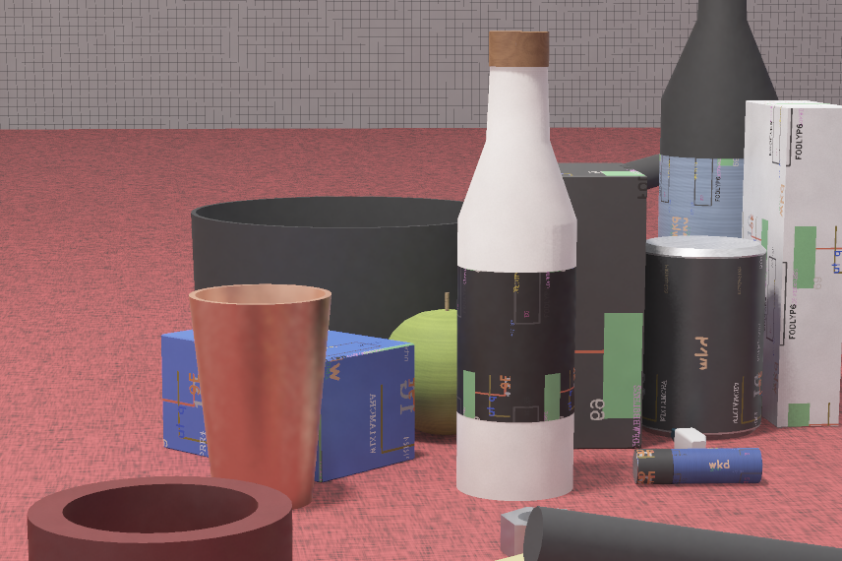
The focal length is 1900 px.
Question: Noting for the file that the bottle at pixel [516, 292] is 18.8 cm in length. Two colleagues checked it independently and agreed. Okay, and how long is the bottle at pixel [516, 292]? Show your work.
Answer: Actual size ~ 18.8 cm (from the question)
So the length is 18.8 cm.
